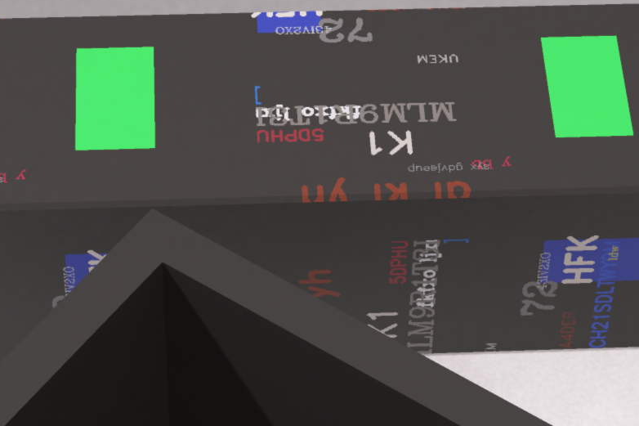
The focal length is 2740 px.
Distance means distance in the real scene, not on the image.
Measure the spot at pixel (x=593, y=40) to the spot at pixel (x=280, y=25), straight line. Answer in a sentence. The segment joining the spot at pixel (x=593, y=40) and the spot at pixel (x=280, y=25) has a length of 5.5 cm.
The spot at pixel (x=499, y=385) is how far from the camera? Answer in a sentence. Seen from the camera, the spot at pixel (x=499, y=385) lies at a depth of 48 cm.
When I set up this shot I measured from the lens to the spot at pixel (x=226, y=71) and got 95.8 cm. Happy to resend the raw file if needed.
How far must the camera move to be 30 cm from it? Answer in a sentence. It works out to 65.8 cm.
